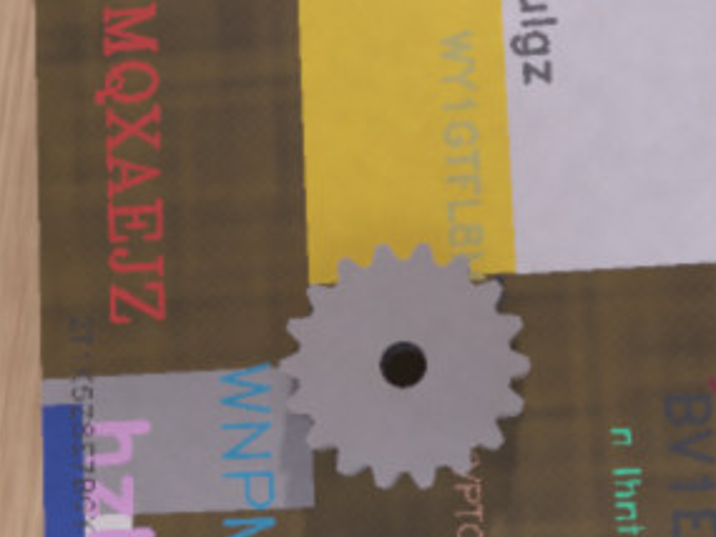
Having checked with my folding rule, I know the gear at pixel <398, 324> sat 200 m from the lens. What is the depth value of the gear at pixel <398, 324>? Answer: About 204 mm, going by the photo. Is 200 m a typo?
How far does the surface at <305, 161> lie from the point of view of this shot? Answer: 230 mm
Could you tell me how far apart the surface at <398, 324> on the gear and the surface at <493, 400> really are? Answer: 23 mm
